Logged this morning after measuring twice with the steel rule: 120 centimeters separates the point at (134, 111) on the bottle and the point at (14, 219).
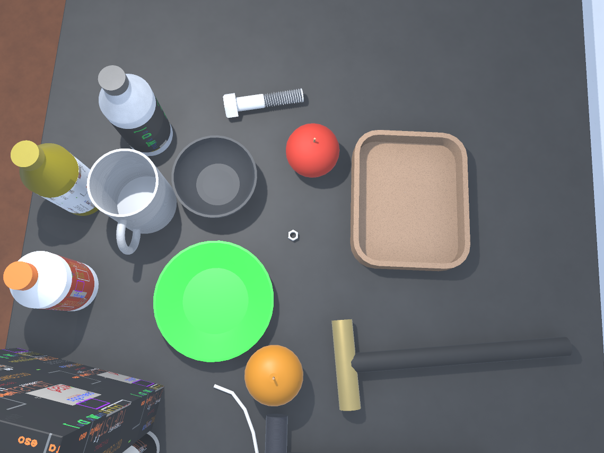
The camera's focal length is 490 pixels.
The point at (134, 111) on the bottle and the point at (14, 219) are 120 centimeters apart.
